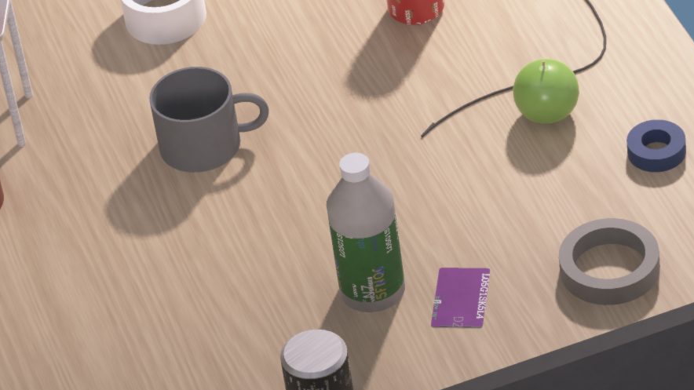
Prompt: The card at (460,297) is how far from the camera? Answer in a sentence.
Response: The card at (460,297) has a depth from the camera of 3.31m.

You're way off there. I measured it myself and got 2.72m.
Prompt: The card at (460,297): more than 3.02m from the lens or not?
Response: nope

